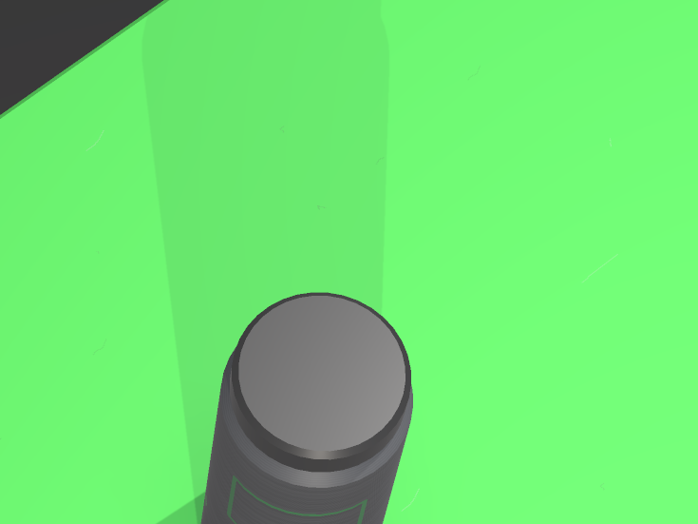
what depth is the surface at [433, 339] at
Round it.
133 cm.
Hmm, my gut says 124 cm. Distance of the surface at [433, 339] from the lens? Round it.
133 cm.
